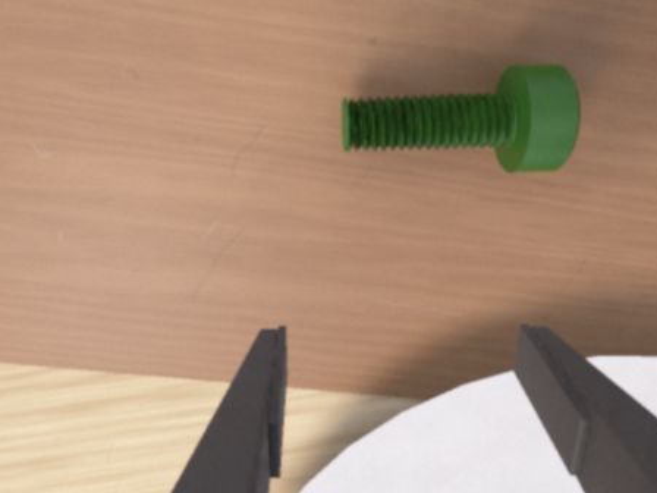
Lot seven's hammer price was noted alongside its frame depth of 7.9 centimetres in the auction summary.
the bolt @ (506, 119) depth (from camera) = 14.8 centimetres
